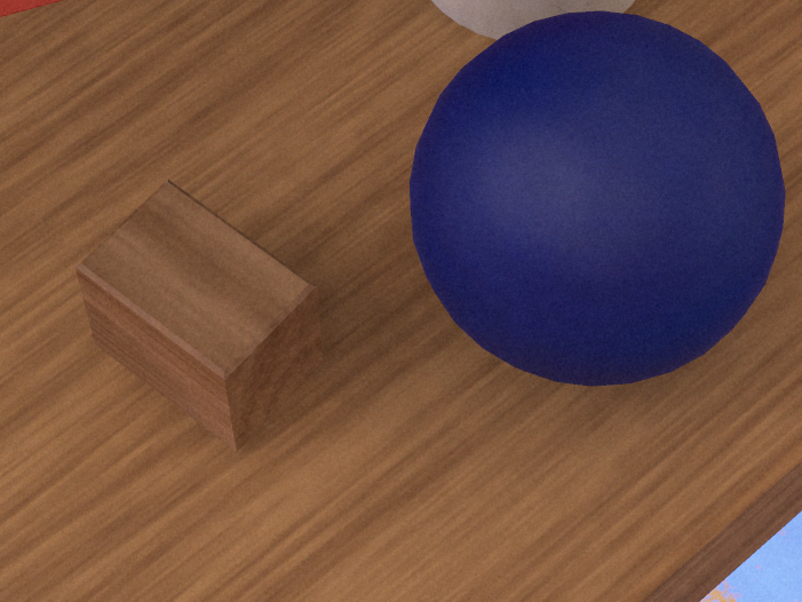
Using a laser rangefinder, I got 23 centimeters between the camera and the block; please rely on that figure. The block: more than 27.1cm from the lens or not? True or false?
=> false
